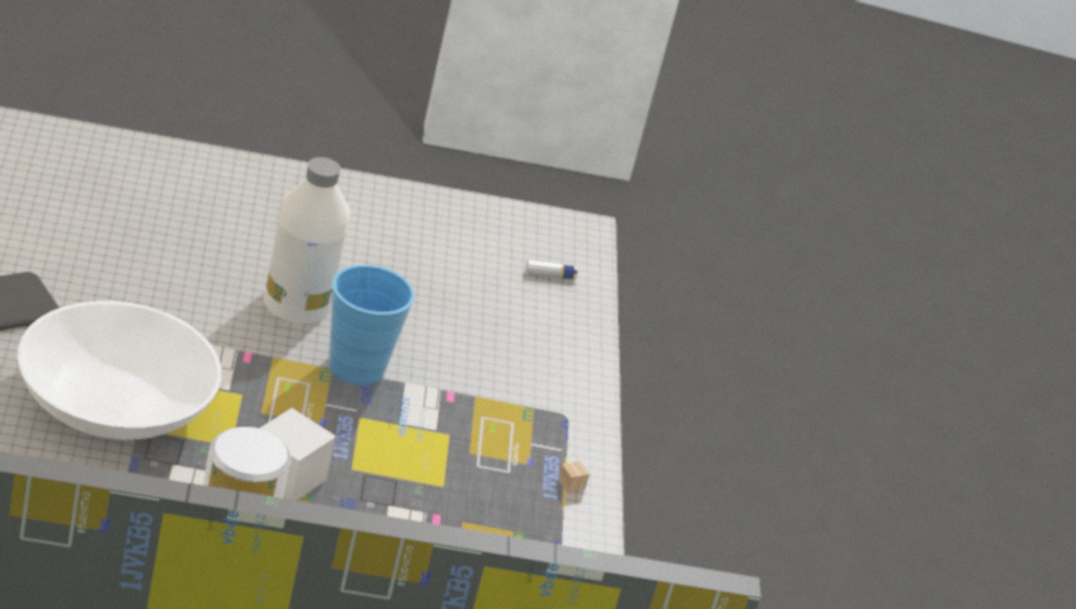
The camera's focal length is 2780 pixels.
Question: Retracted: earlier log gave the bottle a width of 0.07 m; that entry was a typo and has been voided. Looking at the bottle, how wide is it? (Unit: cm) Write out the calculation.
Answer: Distance from the camera: about 255.4 cm
Edge pixels: (275, 233), (342, 246)
Size in pixels = sqrt((342 - 275)^2 + (246 - 233)^2) = 68 px
True size = distance from the camera * size in pixels / focal length = 255.4 * 68 / 2780 = 6.2 cm
